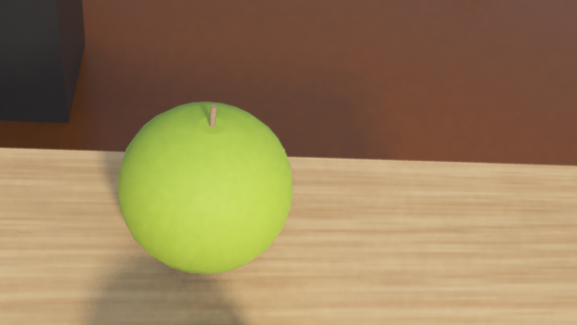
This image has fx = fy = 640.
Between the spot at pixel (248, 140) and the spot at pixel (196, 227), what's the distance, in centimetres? Around 4.3 cm.
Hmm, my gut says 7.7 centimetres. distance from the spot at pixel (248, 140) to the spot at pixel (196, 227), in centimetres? Around 4.3 cm.
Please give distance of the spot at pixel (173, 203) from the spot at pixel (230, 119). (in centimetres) Around 4.6 cm.
